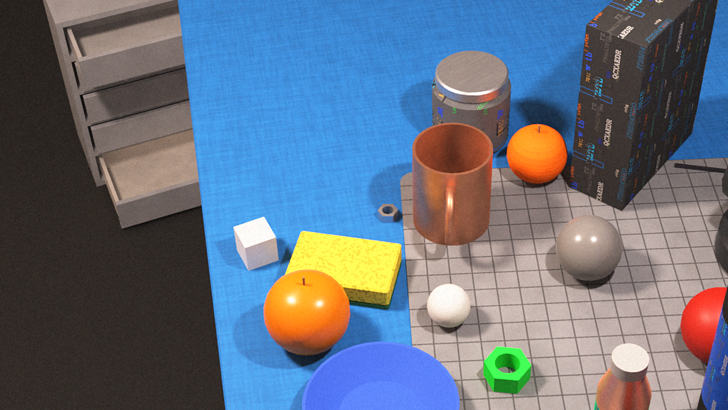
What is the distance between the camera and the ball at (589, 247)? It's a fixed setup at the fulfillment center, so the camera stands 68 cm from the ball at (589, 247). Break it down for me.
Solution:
Distance = 68.0 cm (given)
No estimate is needed, so the answer is 68.0 cm.
